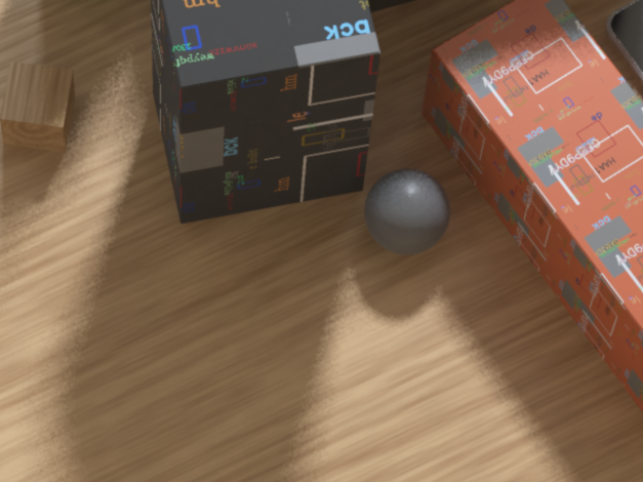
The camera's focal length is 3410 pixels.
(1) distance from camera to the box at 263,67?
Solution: 1.56 m
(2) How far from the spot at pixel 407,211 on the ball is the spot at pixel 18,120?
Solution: 0.2 m
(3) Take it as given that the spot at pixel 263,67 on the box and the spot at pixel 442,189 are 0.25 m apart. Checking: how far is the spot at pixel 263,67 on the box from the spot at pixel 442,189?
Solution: 0.25 m
